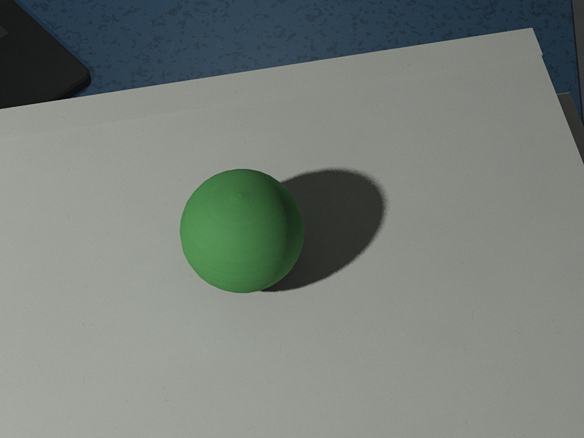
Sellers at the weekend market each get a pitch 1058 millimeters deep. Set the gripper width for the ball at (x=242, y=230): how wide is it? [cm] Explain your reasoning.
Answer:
Distance ≈ 37.1 cm
Edges: (179, 230), (303, 230)
Apparent size = 303 - 179 = 124 px
Focal length ≈ 1180 px
Physical size = distance · apparent size / focal length = 37.1 · 124 / 1180 = 3.9 cm
